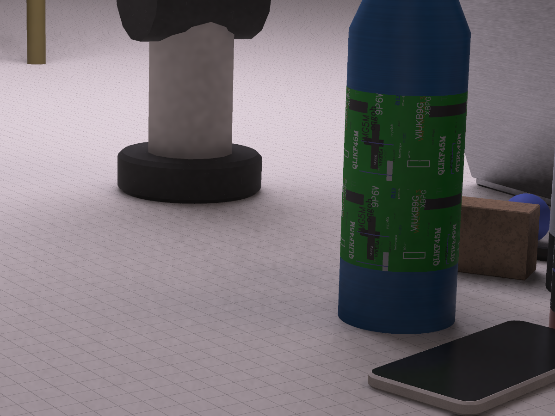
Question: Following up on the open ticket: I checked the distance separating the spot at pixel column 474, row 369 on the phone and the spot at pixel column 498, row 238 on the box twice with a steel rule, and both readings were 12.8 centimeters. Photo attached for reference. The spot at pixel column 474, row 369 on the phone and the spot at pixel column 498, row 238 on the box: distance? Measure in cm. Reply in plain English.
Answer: It comes to 12.8 centimeters.

